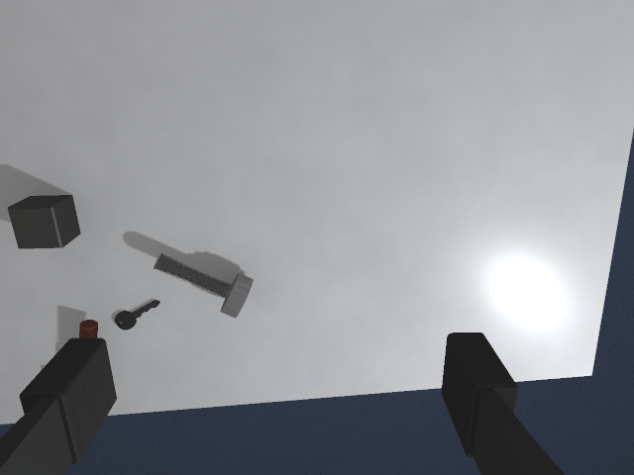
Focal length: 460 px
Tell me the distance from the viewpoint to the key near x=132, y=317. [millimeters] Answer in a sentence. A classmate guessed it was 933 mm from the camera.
Measured from the camera, the key near x=132, y=317 is 437 mm away.
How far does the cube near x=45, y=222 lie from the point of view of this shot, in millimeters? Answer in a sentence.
The distance between the lens and the cube near x=45, y=222 is 366 mm.
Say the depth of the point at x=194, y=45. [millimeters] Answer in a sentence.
In camera coordinates, the point at x=194, y=45 has a depth of 356 mm.
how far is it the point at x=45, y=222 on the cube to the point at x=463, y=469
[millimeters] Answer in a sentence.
A straight line from the point at x=45, y=222 on the cube to the point at x=463, y=469 would be 1862 mm long.
